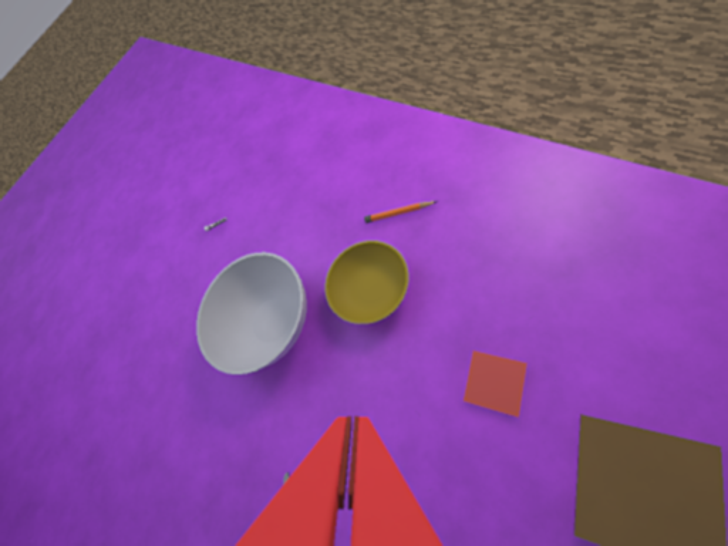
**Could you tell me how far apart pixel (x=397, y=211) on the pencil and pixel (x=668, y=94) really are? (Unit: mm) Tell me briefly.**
The distance is about 1114 millimeters.

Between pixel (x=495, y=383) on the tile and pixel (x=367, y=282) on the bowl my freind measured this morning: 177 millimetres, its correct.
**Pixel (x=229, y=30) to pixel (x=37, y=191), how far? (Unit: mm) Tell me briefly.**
I get 1733 millimeters.

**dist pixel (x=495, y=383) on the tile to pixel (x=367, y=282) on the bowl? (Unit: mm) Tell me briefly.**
Using the given value, 177 millimeters.

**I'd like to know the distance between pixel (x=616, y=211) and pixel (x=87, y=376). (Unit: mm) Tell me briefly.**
It comes to 735 millimeters.

